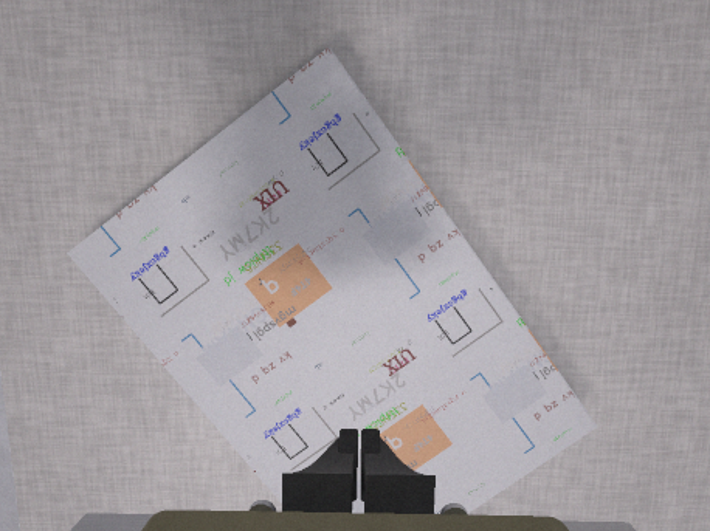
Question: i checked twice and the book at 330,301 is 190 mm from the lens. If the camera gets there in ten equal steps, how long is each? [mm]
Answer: 19

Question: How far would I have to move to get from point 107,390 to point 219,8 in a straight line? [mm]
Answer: 184

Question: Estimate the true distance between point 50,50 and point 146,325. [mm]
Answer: 127

